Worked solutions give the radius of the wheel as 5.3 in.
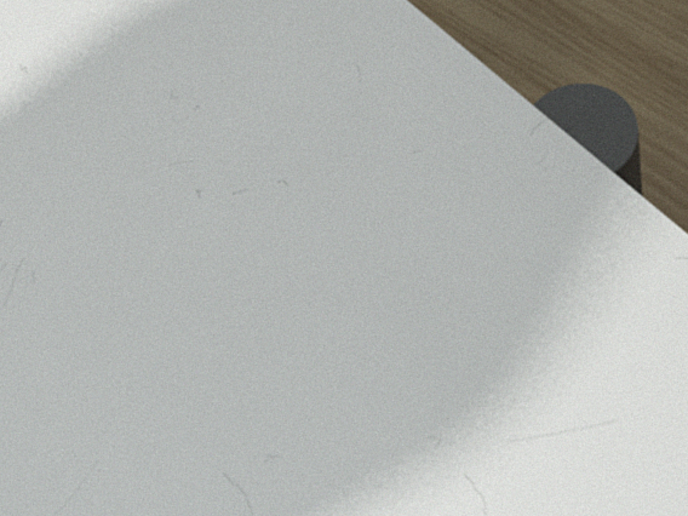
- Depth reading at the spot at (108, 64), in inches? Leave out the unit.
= 10
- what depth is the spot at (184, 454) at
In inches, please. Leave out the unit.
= 8.7
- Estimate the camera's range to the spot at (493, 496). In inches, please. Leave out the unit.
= 8.2
